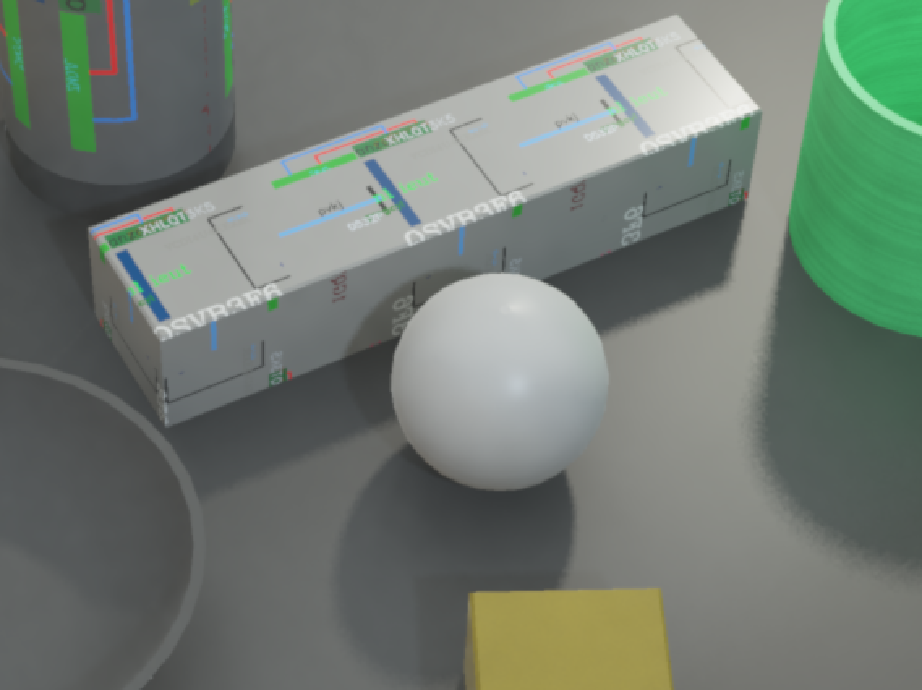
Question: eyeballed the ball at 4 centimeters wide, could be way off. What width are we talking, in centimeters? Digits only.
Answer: 6

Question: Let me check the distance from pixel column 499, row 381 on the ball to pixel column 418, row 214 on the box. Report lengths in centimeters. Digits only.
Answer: 7

